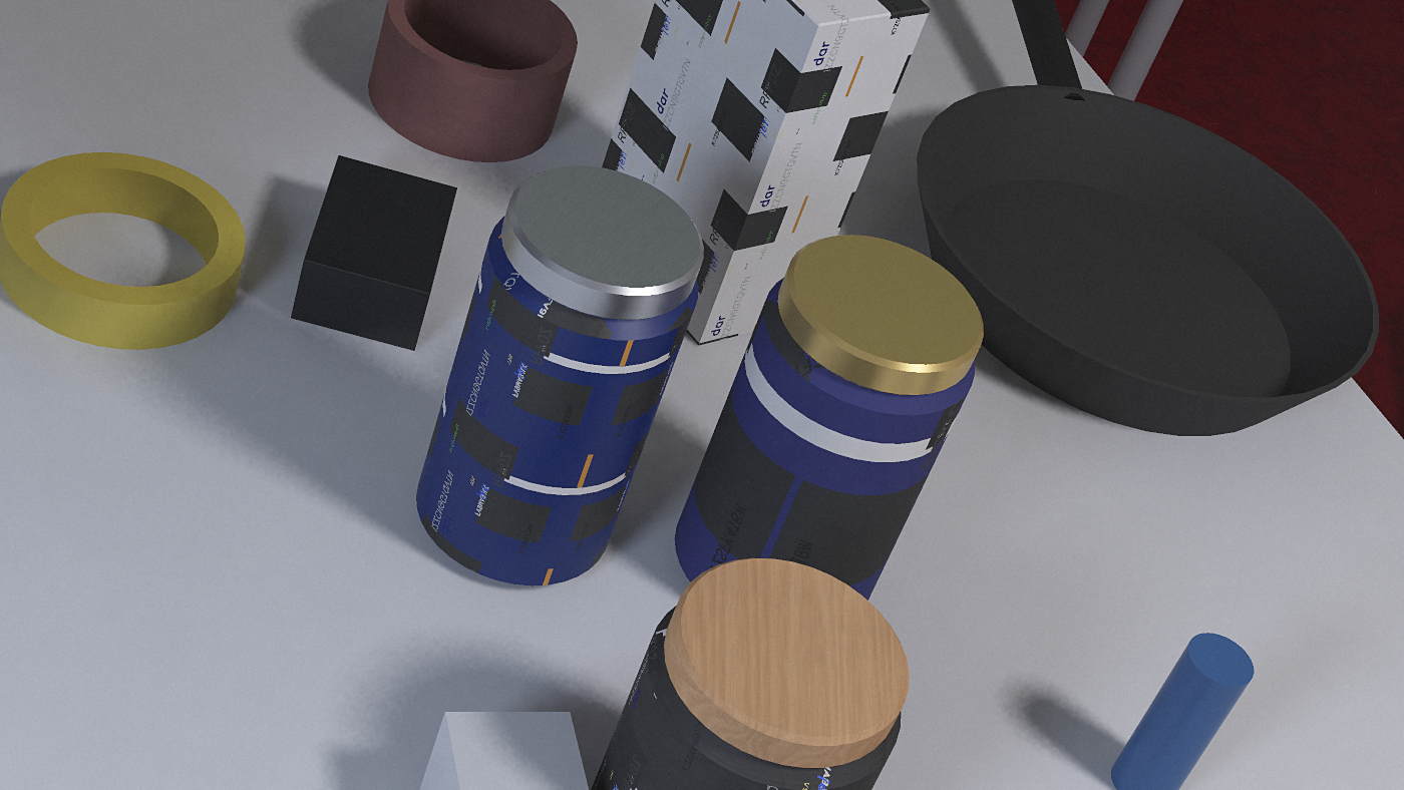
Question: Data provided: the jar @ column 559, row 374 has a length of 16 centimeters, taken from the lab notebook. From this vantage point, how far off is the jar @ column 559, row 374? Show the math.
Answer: Real span ≈ 16.0 cm (from the question)
Opposite edges: (490, 578), (625, 173)
Apparent span = √((625 - 490)² + (578 - 173)²) = 427 px
Focal length ≈ 2340 px
Distance = focal length · real span / apparent span = 2340 · 16.0 / 427 = 87.7 cm
